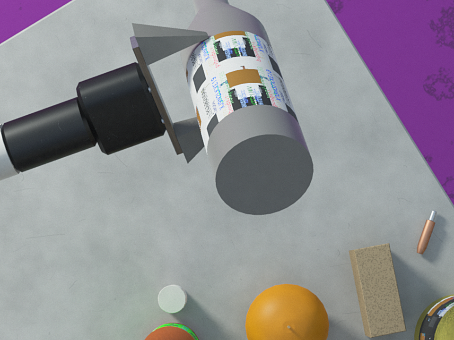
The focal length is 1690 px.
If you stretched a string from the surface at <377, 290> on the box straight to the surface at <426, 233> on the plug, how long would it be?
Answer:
~0.1 m
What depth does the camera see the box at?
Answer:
~1.61 m
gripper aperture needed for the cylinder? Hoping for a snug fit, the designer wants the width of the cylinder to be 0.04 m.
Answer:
~0.03 m
